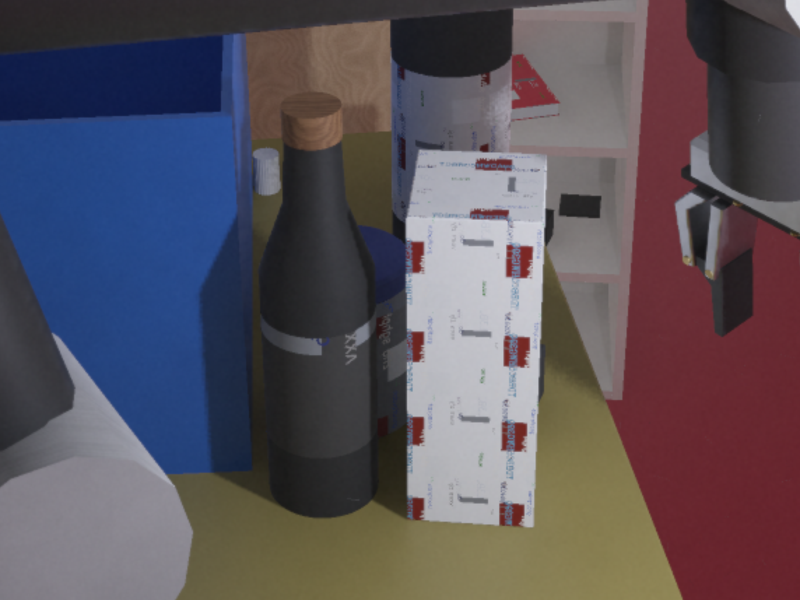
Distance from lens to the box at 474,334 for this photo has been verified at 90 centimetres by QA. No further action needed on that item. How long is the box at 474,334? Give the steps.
Depth = 90.0 cm (given)
Edges: (464, 521), (477, 152)
Size in pixels = √((477 - 464)² + (521 - 152)²) = 369 px
Focal length ≈ 1740 px
Actual size = depth · size in pixels / focal length = 90.0 · 369 / 1740 = 19.1 cm
